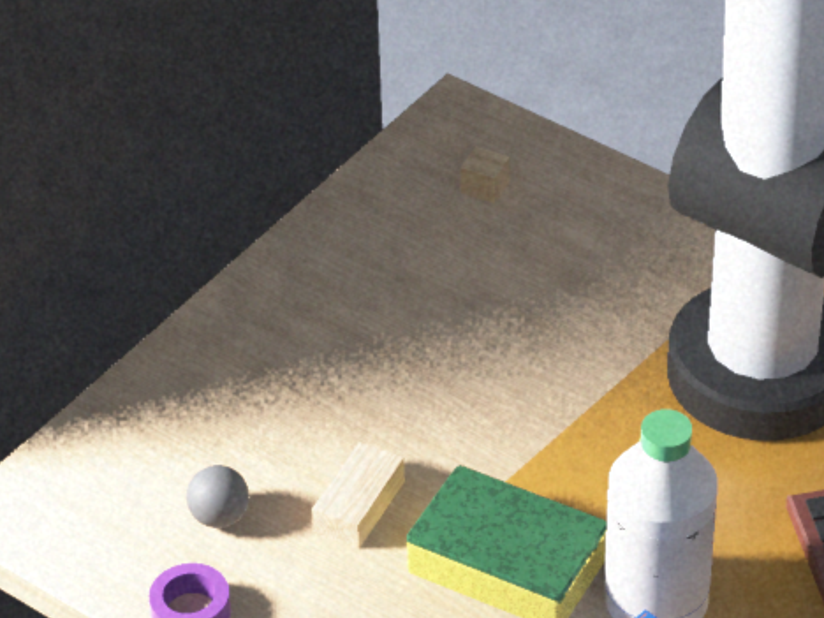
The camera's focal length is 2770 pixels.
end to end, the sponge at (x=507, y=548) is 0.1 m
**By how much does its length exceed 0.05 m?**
0.05 m.

